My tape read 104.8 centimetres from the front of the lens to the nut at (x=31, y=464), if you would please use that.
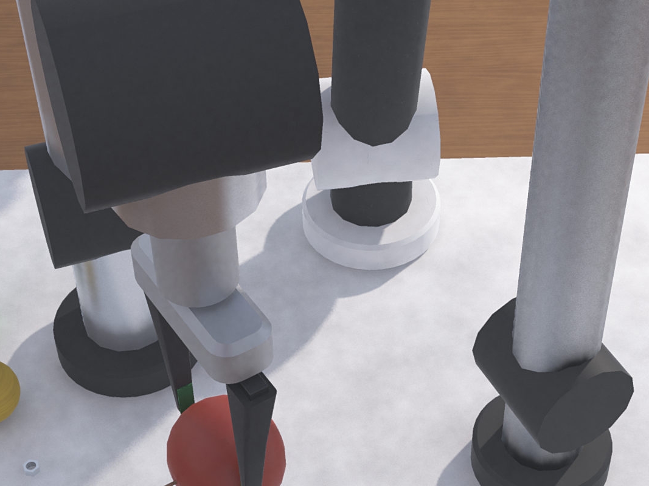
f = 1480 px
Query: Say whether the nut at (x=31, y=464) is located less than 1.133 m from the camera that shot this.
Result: yes
